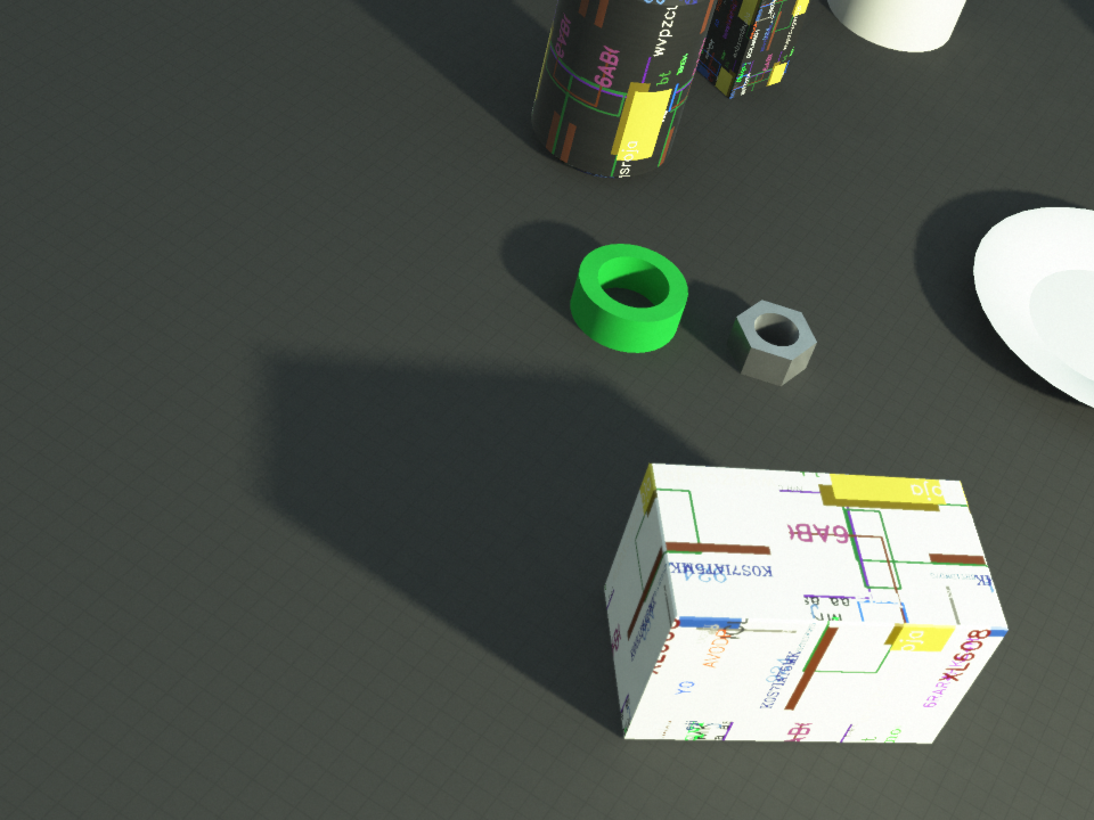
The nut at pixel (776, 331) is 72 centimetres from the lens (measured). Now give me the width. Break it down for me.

Distance = 72.0 cm, as given
Opposite edges: (732, 330), (811, 356)
Apparent size = sqrt((811 - 732)^2 + (356 - 330)^2) = 83 px
Focal length: about 1670 px
True size = distance * apparent size / focal length = 72.0 * 83 / 1670 = 3.6 cm
